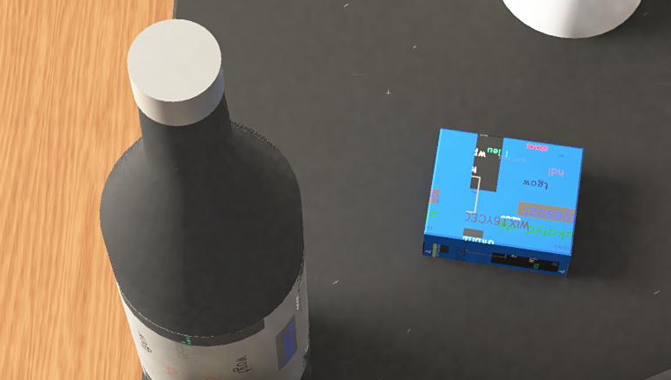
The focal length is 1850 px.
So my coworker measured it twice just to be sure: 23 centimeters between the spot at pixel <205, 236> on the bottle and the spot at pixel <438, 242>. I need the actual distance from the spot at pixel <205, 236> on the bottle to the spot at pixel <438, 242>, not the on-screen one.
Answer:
23 centimeters
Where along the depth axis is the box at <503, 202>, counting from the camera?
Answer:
85.8 centimeters
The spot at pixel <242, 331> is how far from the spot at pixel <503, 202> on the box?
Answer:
19.7 centimeters
